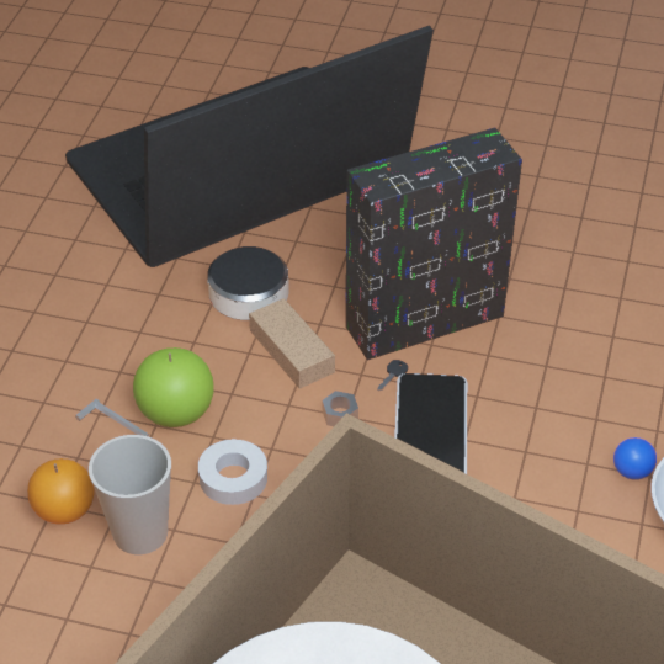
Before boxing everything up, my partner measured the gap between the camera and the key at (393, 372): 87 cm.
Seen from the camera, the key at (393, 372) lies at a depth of 87 cm.
